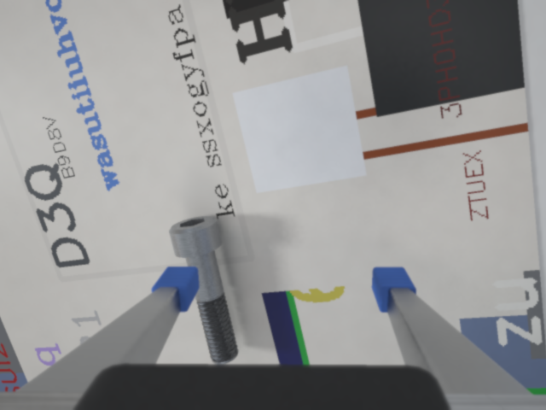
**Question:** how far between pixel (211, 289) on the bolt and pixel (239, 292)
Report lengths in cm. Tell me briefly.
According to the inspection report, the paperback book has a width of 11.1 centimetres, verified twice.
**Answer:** About 2.3 centimetres.

